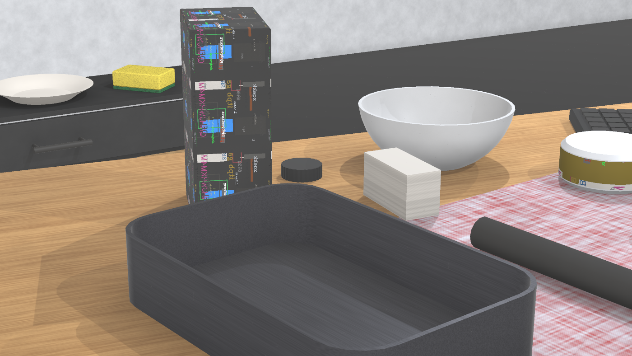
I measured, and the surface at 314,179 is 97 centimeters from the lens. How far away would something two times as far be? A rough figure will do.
That comes to 194 centimeters.
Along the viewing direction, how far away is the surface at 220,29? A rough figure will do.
The camera is 80 centimeters from the surface at 220,29.
